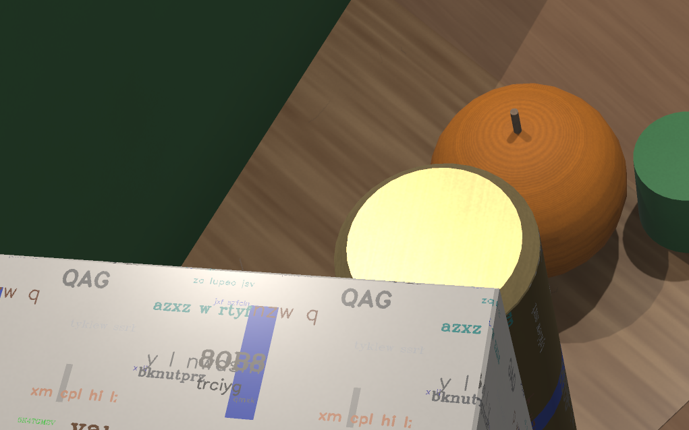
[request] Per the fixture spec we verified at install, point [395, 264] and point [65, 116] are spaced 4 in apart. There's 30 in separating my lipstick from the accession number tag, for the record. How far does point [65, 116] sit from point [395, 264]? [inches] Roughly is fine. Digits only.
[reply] 4
